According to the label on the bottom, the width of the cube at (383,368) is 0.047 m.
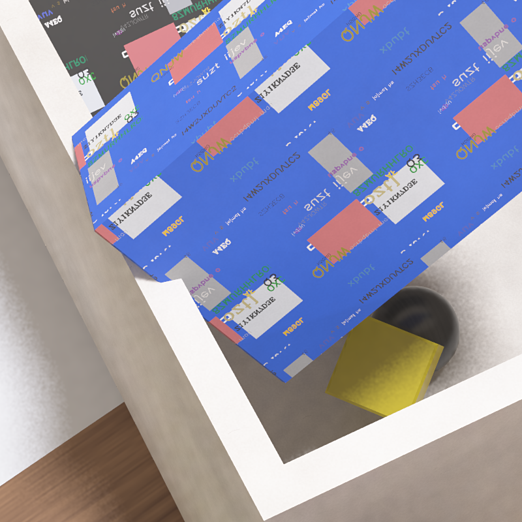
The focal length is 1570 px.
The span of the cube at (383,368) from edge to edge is 0.047 m.
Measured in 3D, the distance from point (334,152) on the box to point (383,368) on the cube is 0.181 m.
